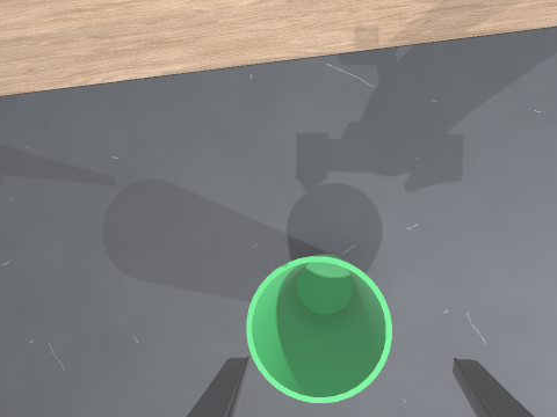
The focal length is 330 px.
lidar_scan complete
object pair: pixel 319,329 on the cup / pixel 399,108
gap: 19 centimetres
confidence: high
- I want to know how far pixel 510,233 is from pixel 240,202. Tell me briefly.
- I get 22.5 centimetres.
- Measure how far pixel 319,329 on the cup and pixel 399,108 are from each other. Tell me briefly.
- It comes to 19 centimetres.
